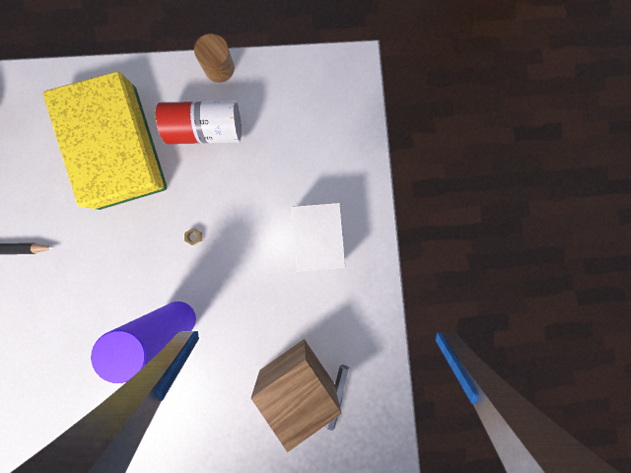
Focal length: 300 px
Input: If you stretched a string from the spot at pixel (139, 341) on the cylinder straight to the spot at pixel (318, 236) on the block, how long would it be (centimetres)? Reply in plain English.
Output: Just about 13.8 centimetres.
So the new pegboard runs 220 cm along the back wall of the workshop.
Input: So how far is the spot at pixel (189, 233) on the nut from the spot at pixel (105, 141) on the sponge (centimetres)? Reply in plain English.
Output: approx 9.6 centimetres
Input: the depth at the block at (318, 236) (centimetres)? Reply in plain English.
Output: Depth: 23.7 centimetres.
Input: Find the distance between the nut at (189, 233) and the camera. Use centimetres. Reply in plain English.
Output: I'd say 25.9 centimetres.
